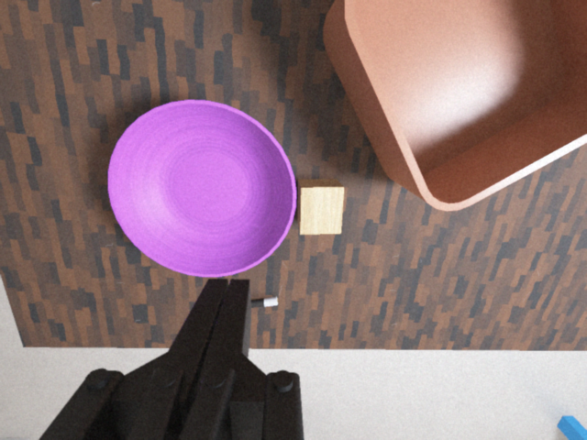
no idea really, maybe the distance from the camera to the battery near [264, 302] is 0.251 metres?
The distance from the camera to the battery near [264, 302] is 0.381 metres.
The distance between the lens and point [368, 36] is 0.286 metres.
